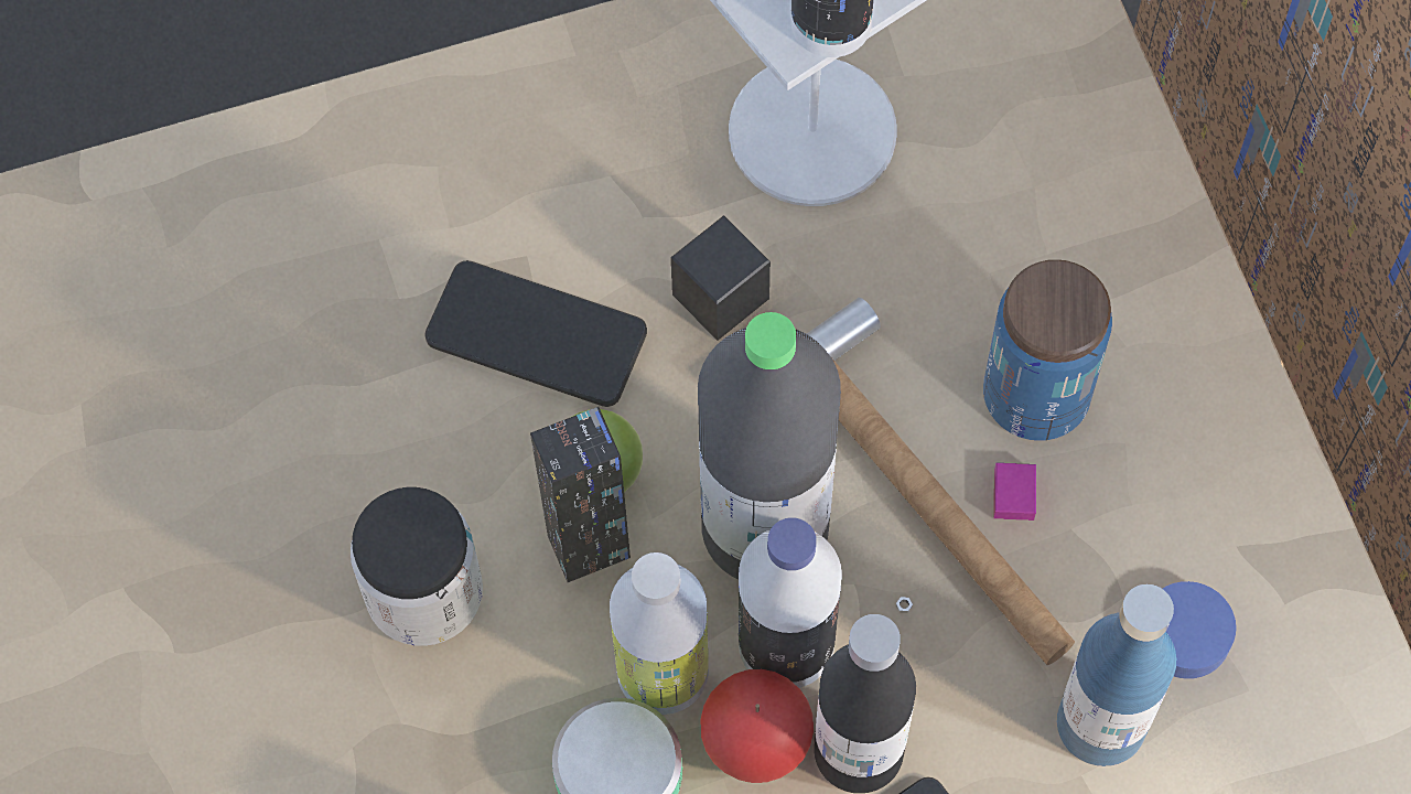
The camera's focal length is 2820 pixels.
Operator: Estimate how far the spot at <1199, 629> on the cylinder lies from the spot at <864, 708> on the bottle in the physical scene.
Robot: roughly 0.29 metres
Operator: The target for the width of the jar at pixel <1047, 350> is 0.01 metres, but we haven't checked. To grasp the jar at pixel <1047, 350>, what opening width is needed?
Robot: roughly 0.07 metres
